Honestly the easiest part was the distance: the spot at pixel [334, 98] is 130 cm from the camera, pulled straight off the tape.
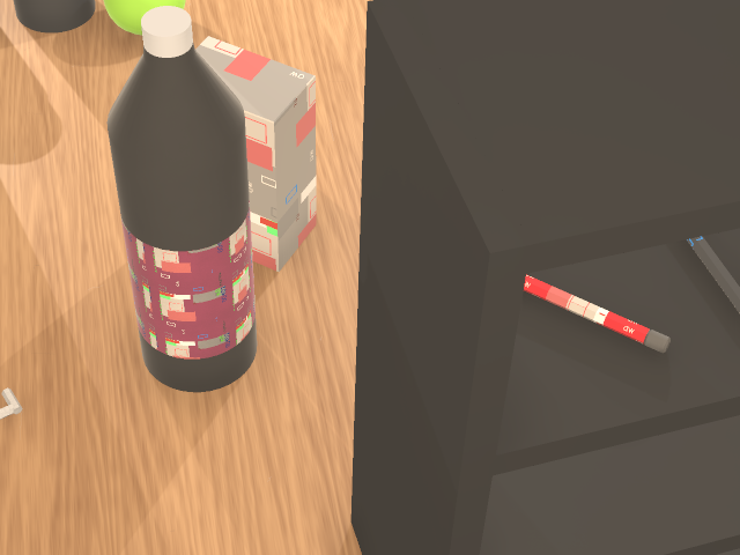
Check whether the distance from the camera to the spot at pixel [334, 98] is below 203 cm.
Yes.
